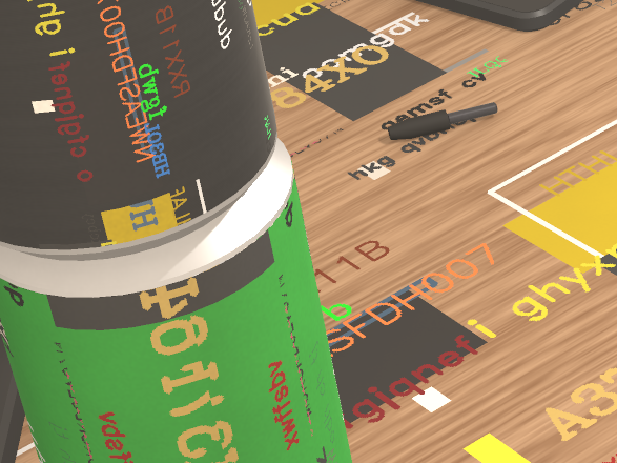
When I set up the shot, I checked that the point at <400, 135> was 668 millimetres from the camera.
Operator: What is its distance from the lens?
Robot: 668 millimetres
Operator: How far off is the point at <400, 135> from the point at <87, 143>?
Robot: about 394 millimetres
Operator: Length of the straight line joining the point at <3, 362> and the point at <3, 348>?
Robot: about 6 millimetres
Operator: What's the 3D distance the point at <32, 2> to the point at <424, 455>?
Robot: about 300 millimetres
